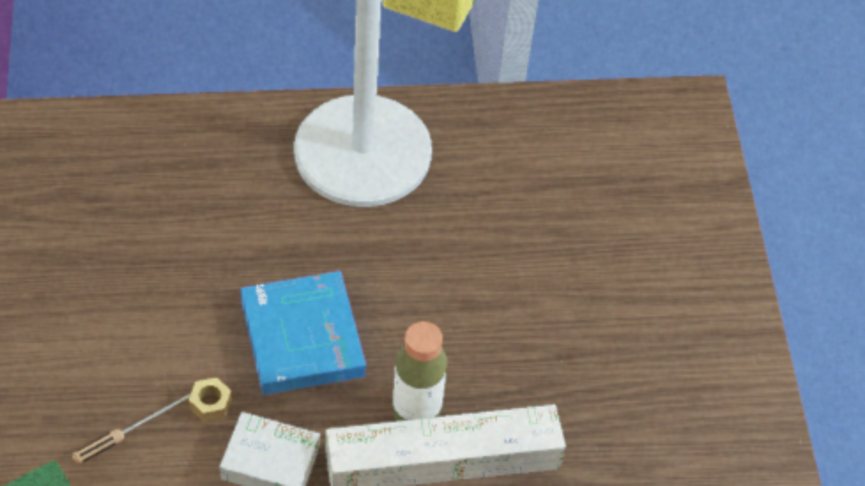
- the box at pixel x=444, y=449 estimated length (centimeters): 20
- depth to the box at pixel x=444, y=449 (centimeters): 141
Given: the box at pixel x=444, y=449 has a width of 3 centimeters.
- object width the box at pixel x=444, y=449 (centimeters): 3
